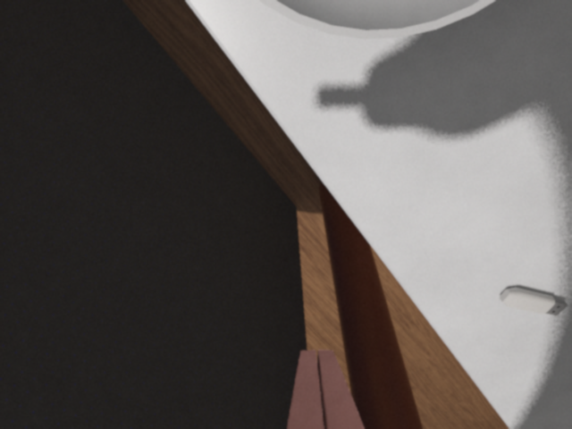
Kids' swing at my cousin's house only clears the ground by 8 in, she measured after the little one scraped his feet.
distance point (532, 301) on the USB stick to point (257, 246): 21 in.
